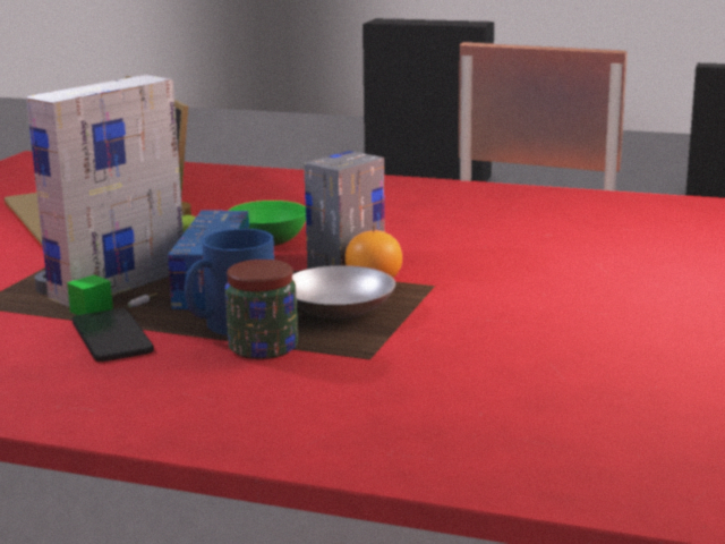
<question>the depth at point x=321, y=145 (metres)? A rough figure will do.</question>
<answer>5.7 metres</answer>
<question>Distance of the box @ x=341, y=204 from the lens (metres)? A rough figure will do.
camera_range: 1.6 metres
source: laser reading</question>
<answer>1.6 metres</answer>
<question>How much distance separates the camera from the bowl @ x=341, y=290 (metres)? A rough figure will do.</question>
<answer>1.6 metres</answer>
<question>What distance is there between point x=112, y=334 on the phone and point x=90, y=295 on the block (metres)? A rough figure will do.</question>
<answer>0.1 metres</answer>
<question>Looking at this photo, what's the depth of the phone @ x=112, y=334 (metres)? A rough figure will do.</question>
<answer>1.4 metres</answer>
